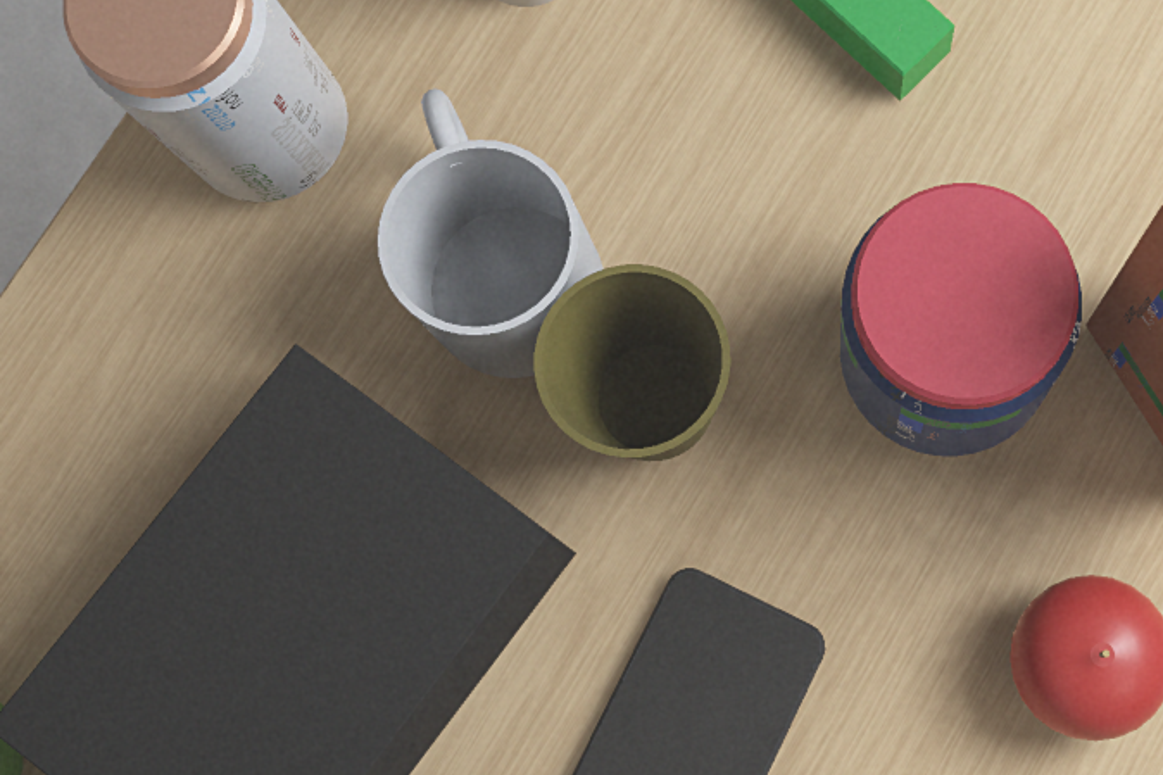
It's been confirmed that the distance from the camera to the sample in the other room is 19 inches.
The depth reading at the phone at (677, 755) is 30.9 inches.
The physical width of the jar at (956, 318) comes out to 3.4 inches.
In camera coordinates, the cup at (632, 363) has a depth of 32.4 inches.
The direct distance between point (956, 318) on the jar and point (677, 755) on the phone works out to 8.5 inches.
